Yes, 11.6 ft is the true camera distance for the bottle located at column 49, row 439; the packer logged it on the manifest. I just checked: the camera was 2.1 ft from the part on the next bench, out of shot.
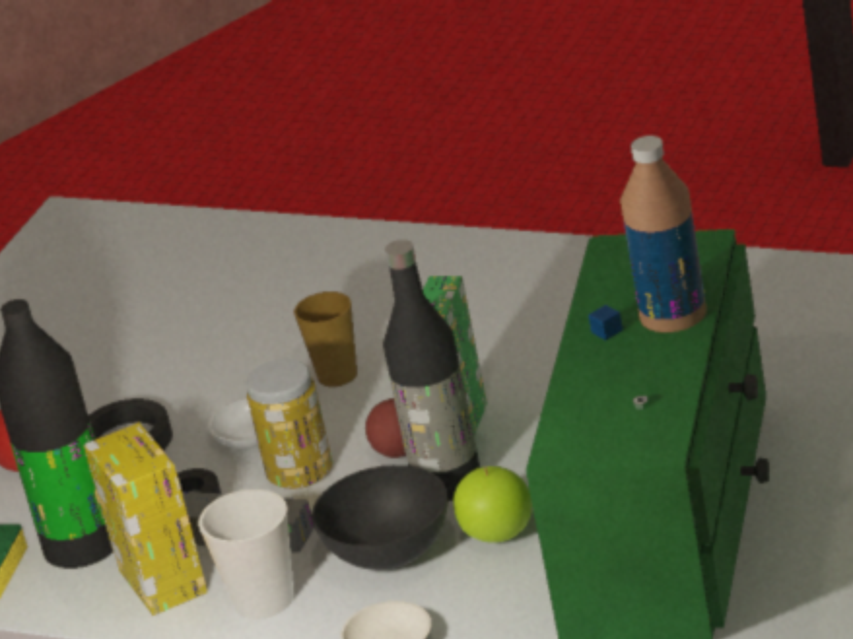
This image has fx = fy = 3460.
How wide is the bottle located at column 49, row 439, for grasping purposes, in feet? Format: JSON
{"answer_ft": 0.3}

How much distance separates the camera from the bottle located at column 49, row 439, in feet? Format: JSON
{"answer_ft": 11.6}

